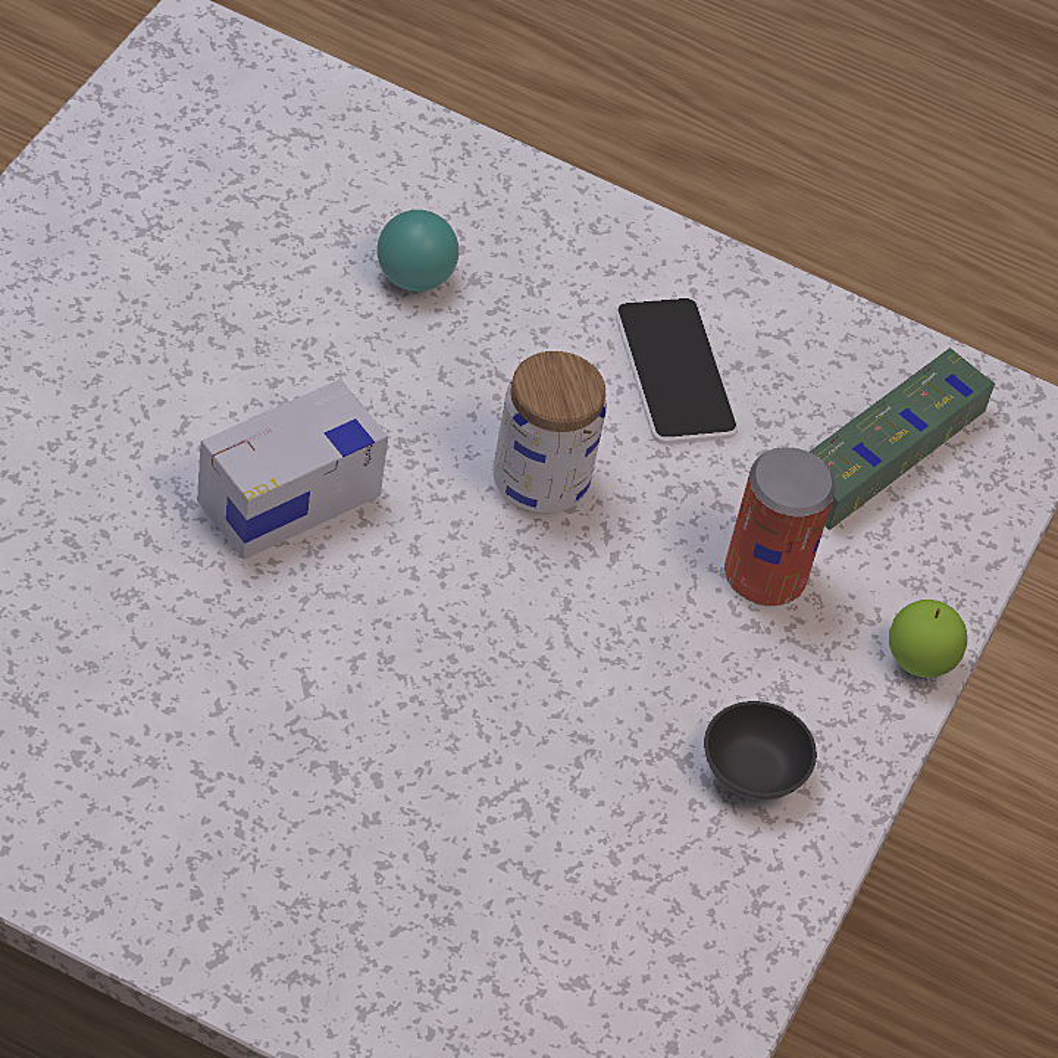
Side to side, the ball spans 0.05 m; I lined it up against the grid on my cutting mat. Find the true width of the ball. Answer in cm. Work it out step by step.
Actual span ≈ 5.0 cm (your figure)
No estimate is needed, so the answer is 5.0 cm.
